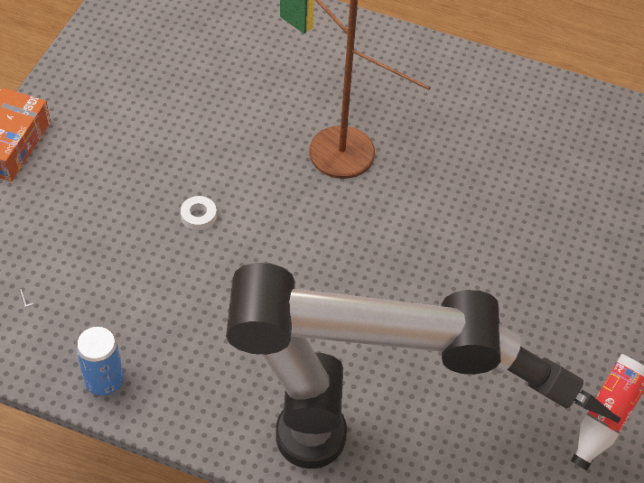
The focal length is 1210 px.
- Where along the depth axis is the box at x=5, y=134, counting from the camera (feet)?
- 7.5ft.
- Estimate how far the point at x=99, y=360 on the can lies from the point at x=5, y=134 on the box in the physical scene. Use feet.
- 1.9ft.
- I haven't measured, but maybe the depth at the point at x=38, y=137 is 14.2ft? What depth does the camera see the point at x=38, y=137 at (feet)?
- 7.7ft.
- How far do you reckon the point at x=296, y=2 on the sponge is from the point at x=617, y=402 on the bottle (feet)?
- 2.9ft.
